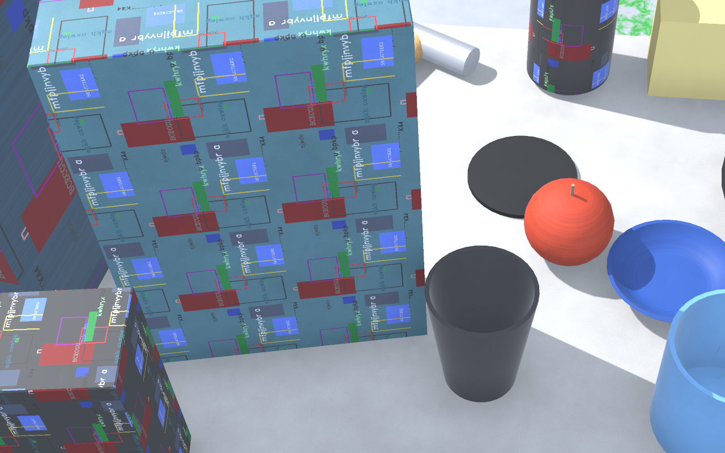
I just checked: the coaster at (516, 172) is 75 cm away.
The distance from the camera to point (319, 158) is 54 cm.
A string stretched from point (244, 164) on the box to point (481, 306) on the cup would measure 18 cm.
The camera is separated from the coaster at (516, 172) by 75 cm.
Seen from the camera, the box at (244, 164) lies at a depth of 54 cm.
